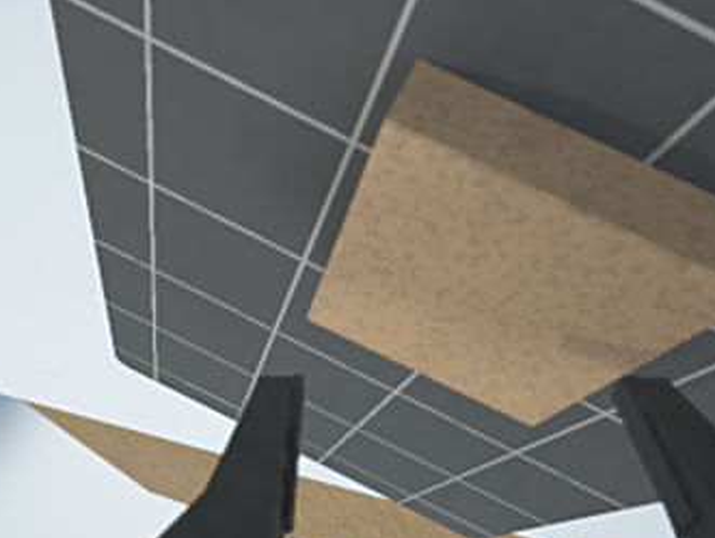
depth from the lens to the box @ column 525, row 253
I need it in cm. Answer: About 10.6 cm.
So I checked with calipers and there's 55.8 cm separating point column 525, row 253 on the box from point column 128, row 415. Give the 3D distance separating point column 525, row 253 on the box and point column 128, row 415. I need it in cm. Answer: 55.8 cm.
